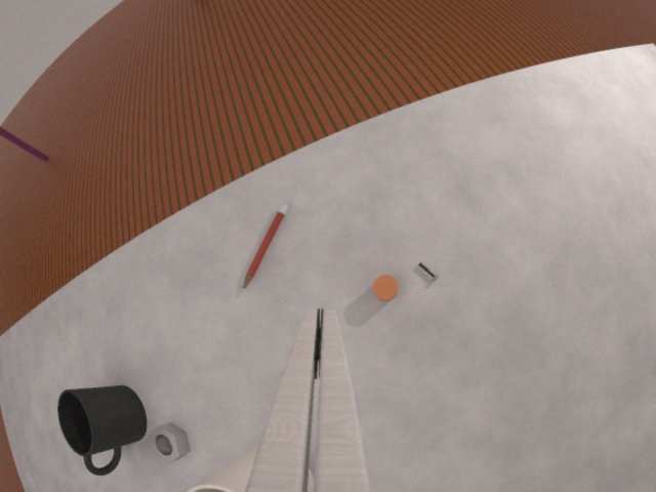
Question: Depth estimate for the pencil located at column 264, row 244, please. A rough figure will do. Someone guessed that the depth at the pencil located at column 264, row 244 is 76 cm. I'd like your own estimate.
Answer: 29 cm

